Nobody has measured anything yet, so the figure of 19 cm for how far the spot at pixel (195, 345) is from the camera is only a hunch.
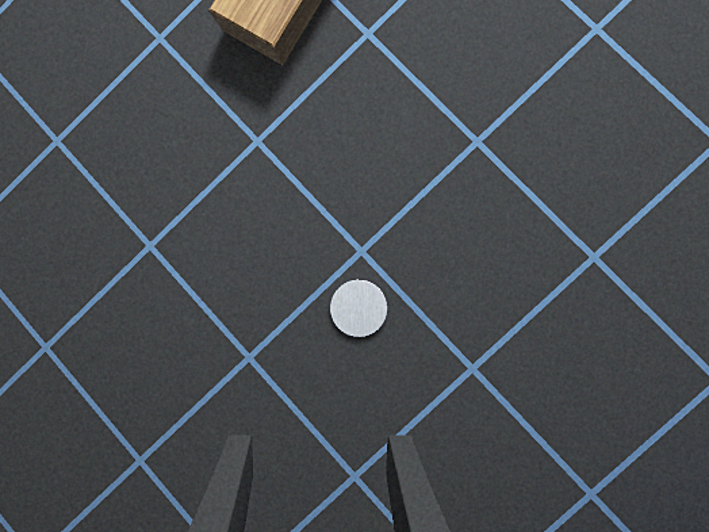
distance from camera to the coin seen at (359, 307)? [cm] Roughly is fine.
21 cm
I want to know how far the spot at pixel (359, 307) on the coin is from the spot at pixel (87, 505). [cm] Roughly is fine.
13 cm
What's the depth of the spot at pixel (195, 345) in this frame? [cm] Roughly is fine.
21 cm
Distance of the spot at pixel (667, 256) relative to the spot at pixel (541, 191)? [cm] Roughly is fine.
5 cm
